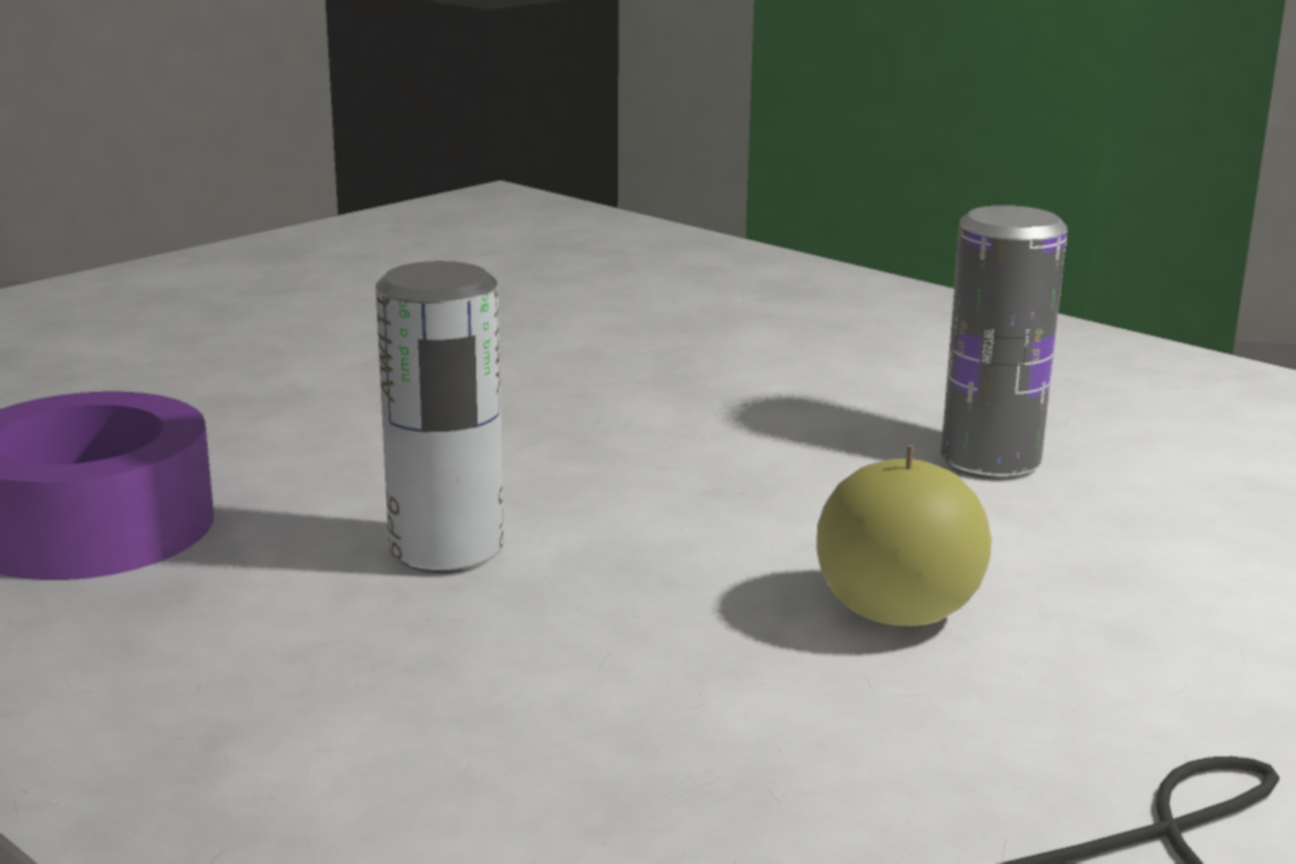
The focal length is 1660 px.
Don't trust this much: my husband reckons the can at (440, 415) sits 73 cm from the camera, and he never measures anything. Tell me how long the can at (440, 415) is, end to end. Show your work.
Distance from the camera ≈ 73.8 cm
Opposite edges: (435, 261), (444, 572)
Span in pixels = √((444 - 435)² + (572 - 261)²) = 311 px
Real span = distance from the camera × span in pixels / focal length = 73.8 × 311 / 1660 = 13.8 cm
